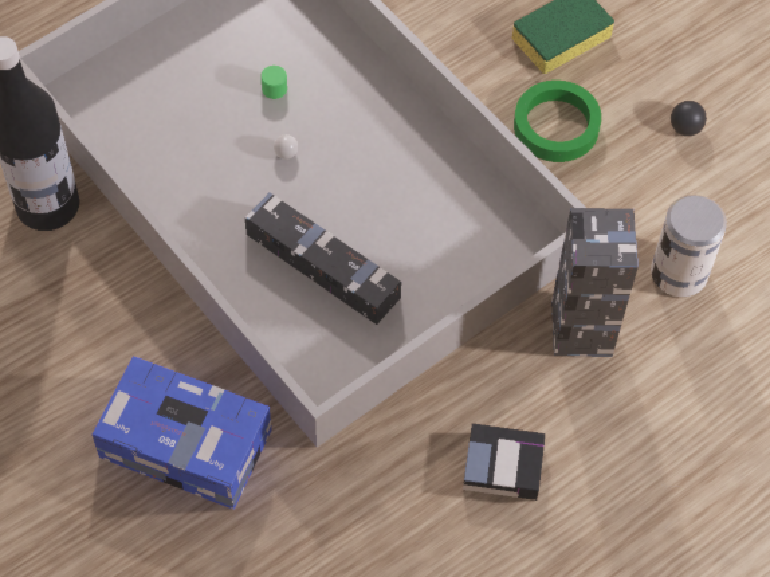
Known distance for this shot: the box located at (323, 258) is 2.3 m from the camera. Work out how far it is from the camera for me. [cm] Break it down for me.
Distance from the camera = 230.0 cm (from the question)
So the depth is 230.0 cm.
